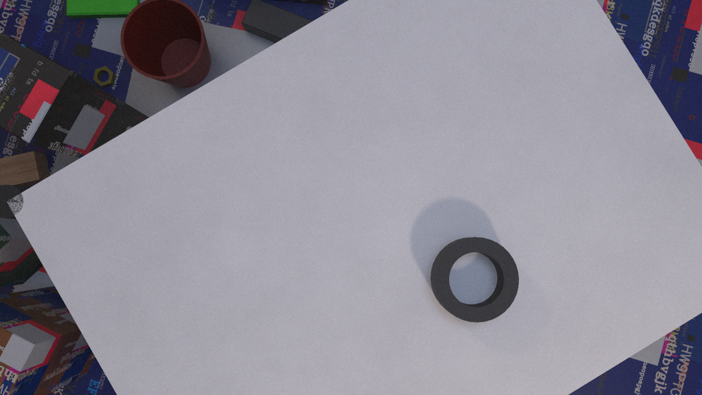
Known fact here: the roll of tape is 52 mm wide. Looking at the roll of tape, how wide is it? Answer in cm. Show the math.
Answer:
Actual size = 5.2 cm (your figure)
Answer: 5.2 cm
